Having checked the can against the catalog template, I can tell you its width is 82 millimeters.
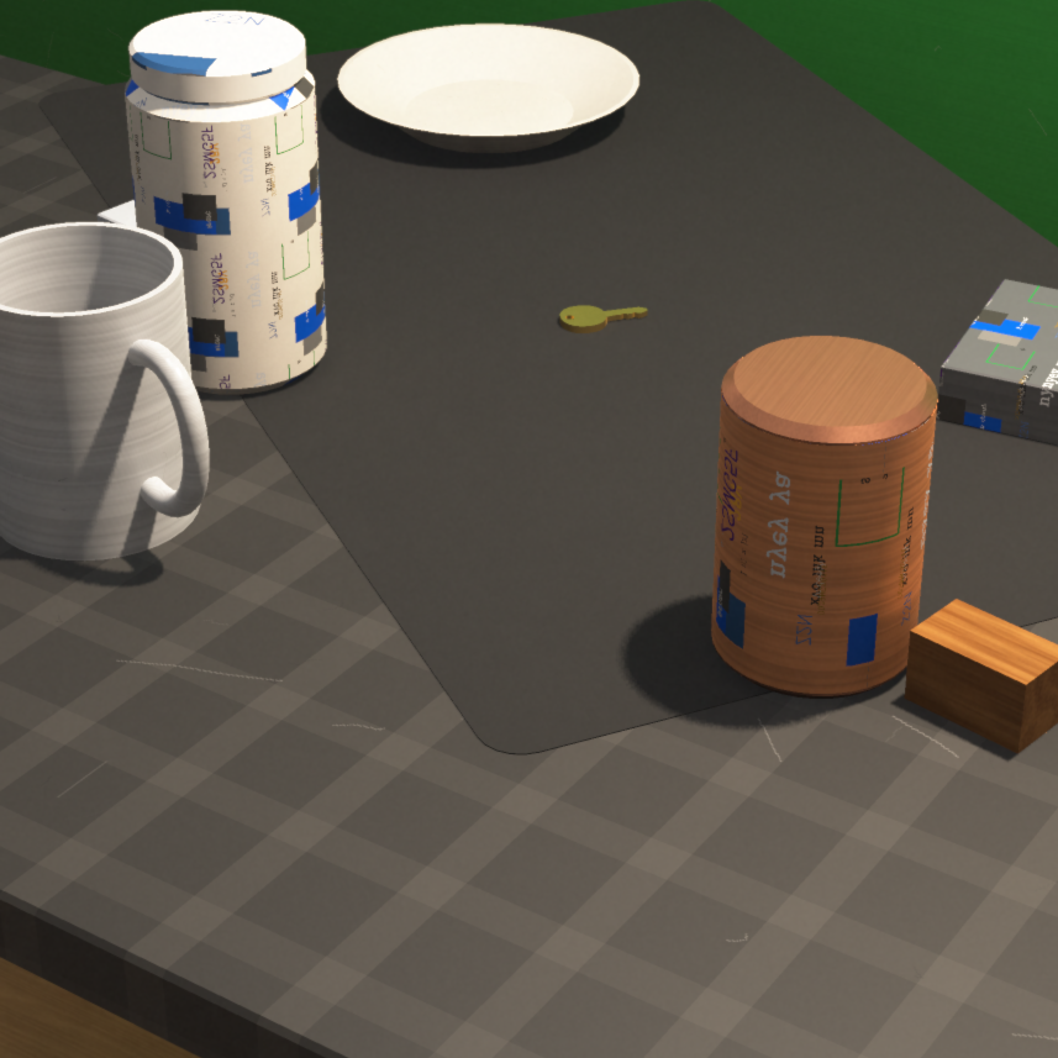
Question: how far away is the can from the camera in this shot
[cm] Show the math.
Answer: Real size = 8.2 cm (given)
Endpoints: (716, 508), (925, 525)
Size in pixels = √((925 - 716)² + (525 - 508)²) = 210 px
Focal length ≈ 2570 px
Depth = focal length × real size / size in pixels = 2570 × 8.2 / 210 = 100.4 cm
